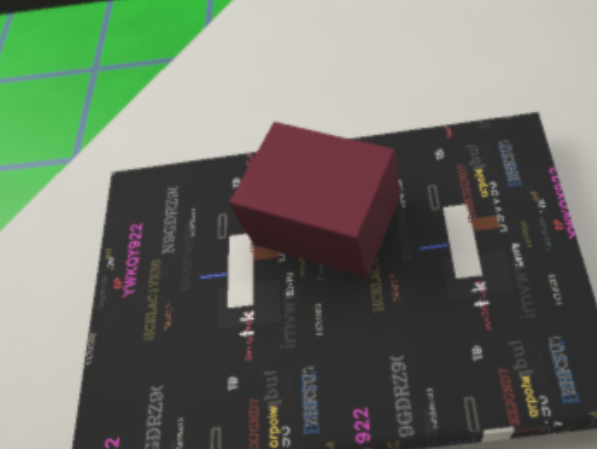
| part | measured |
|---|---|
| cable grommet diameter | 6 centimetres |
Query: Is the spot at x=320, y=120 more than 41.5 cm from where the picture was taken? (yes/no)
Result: No.
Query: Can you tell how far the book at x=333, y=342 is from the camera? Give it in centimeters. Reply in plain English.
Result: 20 cm from the camera.
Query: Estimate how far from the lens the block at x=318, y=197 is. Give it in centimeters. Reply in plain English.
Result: I'd say 19.6 cm.
